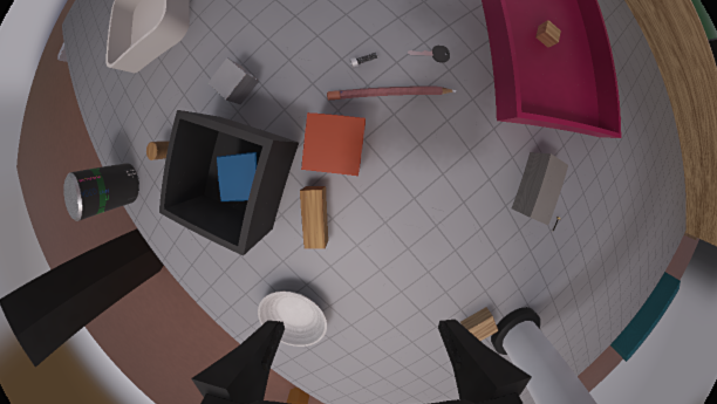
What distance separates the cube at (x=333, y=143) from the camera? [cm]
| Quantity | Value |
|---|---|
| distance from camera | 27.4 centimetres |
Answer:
27.4
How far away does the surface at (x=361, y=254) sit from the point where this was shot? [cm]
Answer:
37.2
